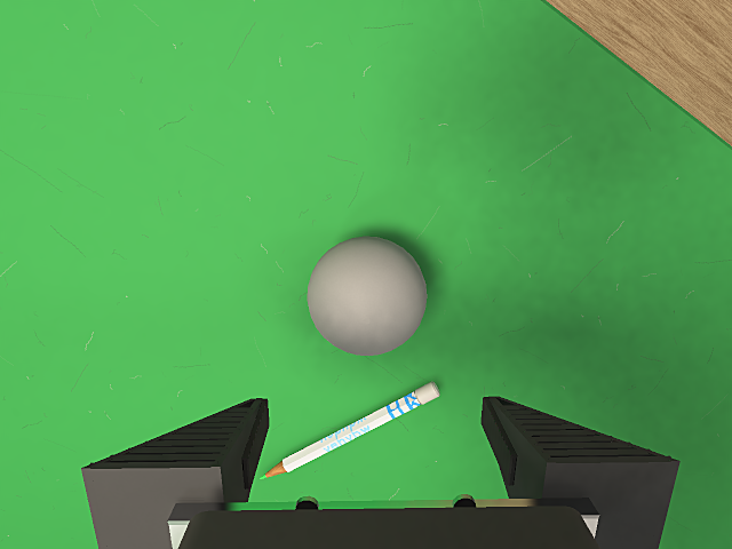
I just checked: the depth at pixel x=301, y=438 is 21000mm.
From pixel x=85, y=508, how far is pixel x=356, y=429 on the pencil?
about 193mm
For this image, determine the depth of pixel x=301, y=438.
It looks closer to 282mm, so I'd double-check that 21000mm.
